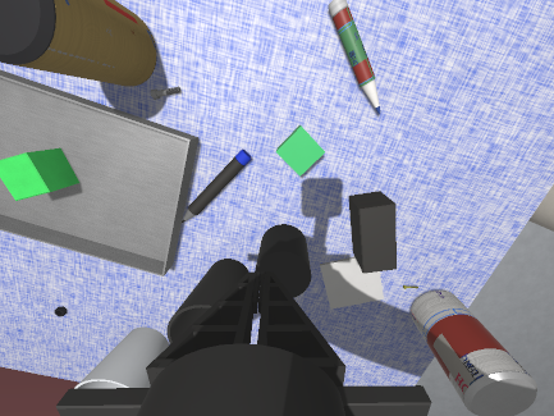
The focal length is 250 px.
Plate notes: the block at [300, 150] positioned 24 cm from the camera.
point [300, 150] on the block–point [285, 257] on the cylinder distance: 11 cm
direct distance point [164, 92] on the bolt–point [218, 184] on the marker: 10 cm
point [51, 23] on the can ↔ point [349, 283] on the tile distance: 35 cm
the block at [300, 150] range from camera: 24 cm
